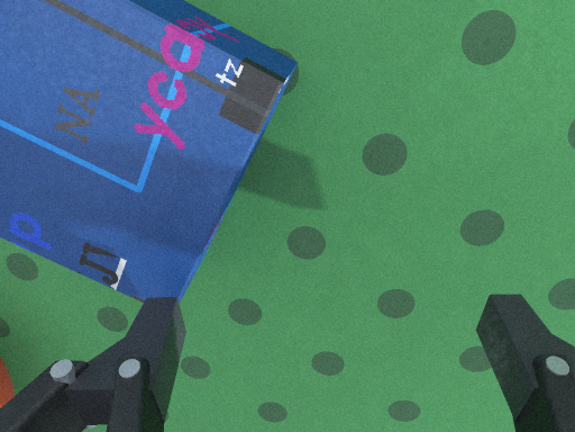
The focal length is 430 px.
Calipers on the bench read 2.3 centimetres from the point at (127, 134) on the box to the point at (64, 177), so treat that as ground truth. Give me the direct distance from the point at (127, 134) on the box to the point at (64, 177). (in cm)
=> 2.3 centimetres
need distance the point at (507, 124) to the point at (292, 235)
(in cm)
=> 7.4 centimetres
